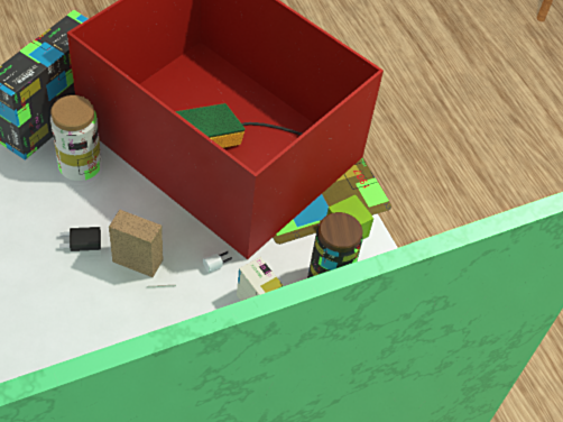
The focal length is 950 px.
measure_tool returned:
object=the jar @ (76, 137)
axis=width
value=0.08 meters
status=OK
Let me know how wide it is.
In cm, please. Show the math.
Real size ≈ 8.0 cm (as stated)
So the width is 8.0 cm.
